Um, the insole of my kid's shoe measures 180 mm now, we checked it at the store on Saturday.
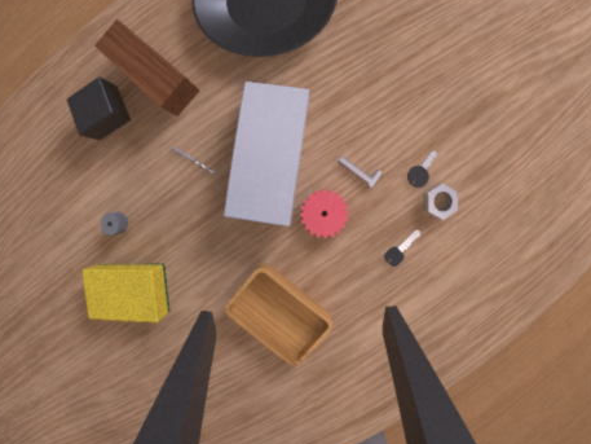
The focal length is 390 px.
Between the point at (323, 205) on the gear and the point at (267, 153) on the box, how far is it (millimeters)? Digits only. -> 78
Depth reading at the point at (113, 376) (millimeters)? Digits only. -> 419
